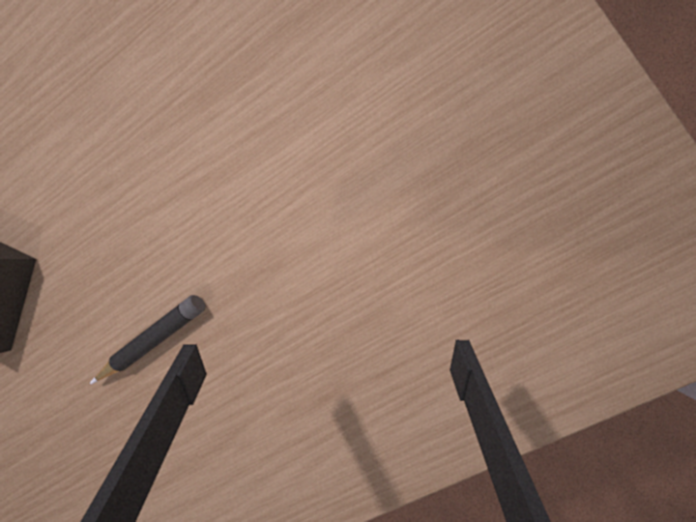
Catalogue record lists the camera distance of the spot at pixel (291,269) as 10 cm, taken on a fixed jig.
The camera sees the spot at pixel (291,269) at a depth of 10 cm.
